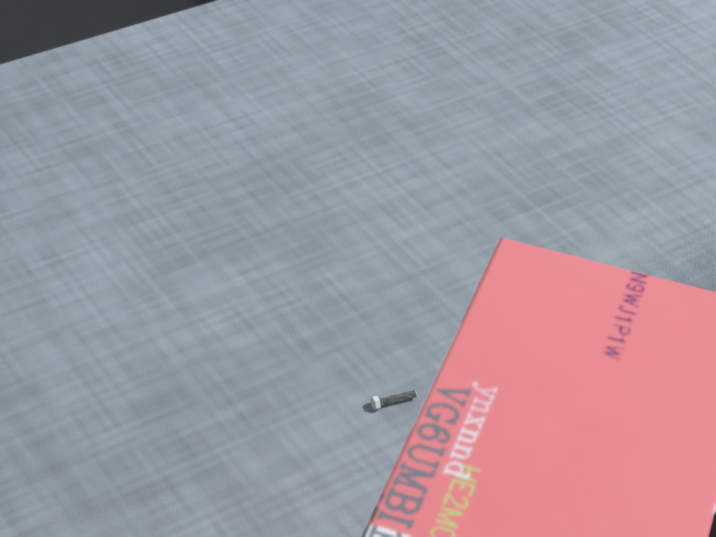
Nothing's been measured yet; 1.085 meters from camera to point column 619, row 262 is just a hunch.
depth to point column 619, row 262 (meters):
0.712
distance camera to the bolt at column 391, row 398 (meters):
0.64
